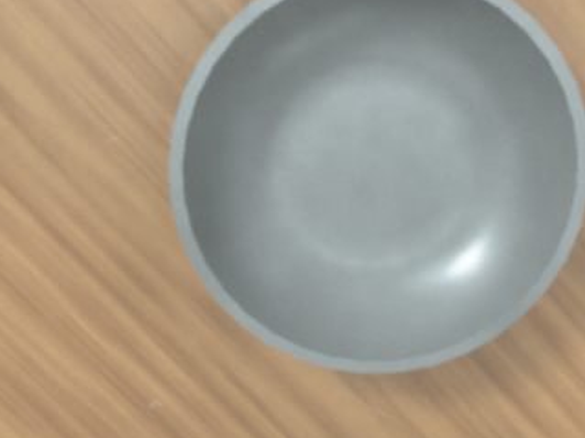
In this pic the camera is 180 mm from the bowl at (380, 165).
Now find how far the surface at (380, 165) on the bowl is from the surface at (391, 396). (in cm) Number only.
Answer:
6.3
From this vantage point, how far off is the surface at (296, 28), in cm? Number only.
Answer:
16.5
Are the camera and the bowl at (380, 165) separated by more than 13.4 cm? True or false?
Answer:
True
